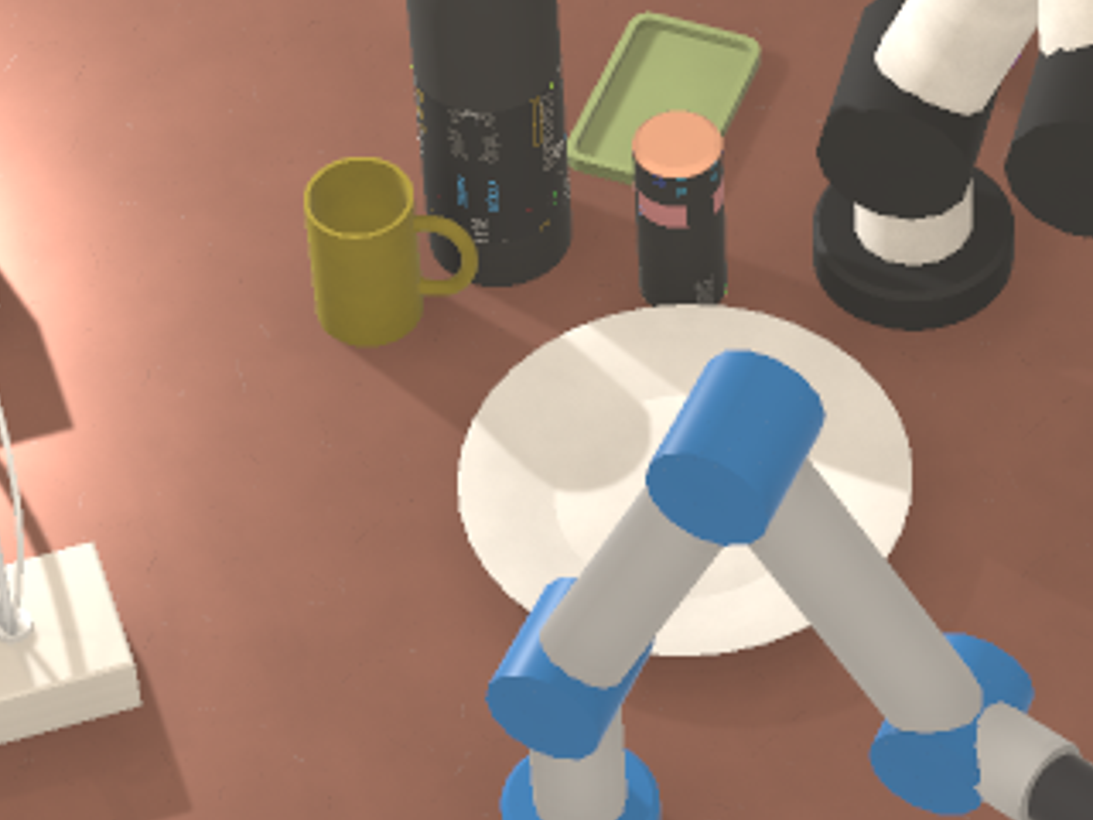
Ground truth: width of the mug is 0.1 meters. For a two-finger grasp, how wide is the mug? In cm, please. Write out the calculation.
Physical size = 10.0 cm (given)
Answer: 10.0 cm
